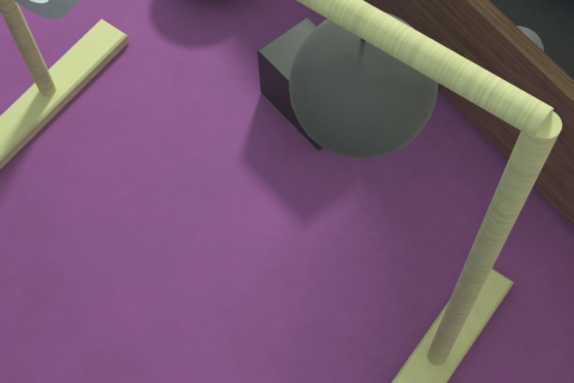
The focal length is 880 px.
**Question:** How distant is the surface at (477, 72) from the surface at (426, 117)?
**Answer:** 5.2 cm

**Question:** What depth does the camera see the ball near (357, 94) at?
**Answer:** 36.3 cm

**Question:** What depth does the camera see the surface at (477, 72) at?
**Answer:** 33.4 cm

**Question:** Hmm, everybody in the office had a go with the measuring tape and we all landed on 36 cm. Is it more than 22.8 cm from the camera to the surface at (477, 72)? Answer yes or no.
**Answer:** Yes

